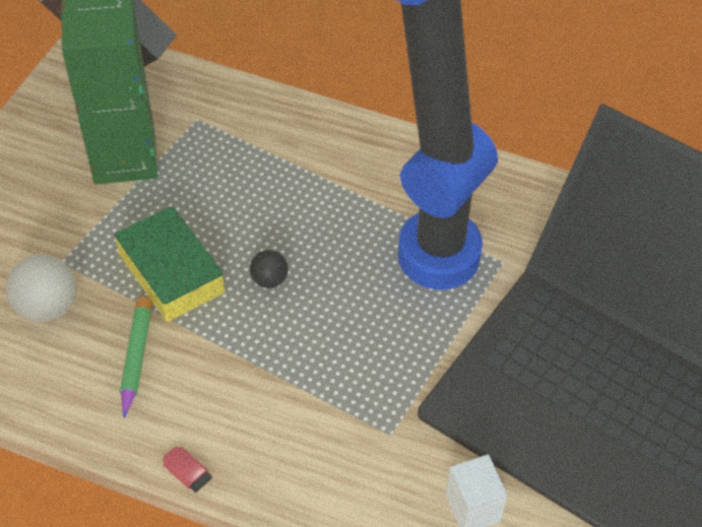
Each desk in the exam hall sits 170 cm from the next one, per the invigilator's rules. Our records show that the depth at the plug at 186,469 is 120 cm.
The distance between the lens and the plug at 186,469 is 120 cm.
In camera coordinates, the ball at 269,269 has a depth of 131.1 cm.
